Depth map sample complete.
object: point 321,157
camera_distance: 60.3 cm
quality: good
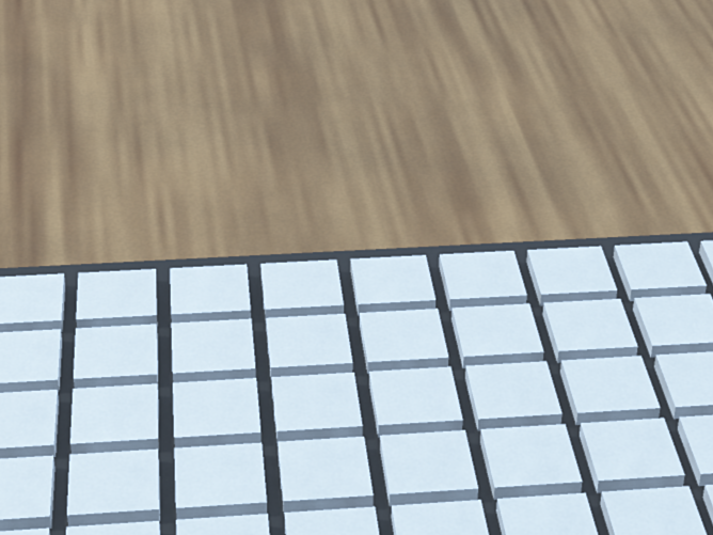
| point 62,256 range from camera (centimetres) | 55.4 |
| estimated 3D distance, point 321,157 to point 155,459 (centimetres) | 18.7 |
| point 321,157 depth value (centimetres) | 60.3 |
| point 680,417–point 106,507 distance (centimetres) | 15.2 |
